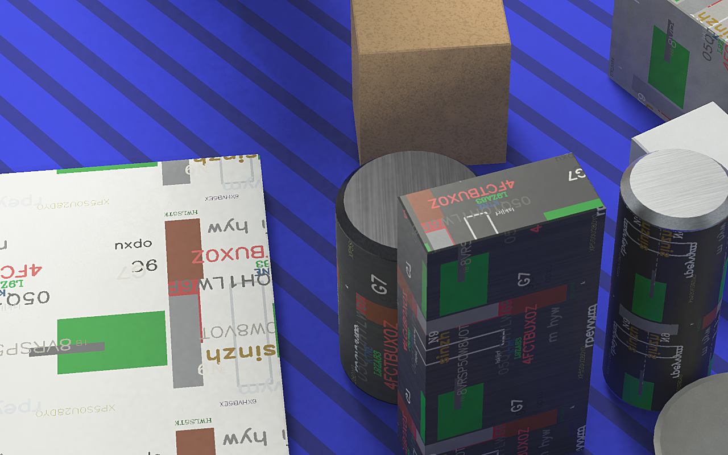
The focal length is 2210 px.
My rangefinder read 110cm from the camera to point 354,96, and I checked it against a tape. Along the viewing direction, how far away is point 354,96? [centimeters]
110cm
